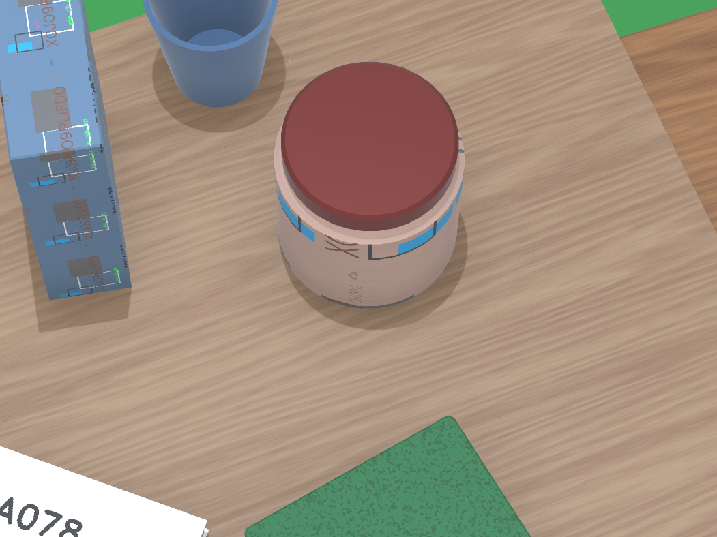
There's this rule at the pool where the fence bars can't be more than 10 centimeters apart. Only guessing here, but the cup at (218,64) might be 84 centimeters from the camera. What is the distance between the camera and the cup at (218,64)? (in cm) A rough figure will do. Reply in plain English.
It's roughly 114 centimeters from the lens.
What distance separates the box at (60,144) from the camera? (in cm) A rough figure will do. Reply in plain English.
101 centimeters.
